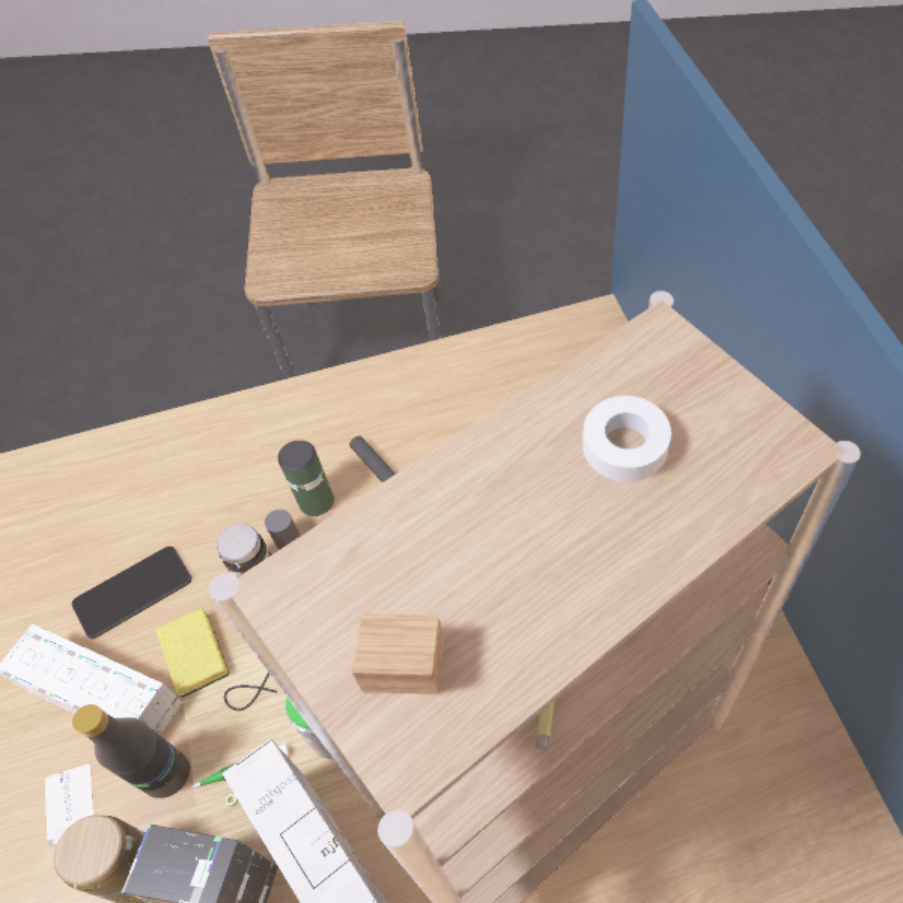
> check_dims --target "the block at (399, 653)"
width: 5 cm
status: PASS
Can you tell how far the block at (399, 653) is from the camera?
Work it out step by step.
Real span ≈ 5.0 cm, as given
Endpoints: (356, 652), (442, 655)
Span in the image = √((442 - 356)² + (655 - 652)²) = 86 px
Focal length ≈ 900 px
Distance = focal length · real span / span in the image = 900 · 5.0 / 86 = 52.3 cm
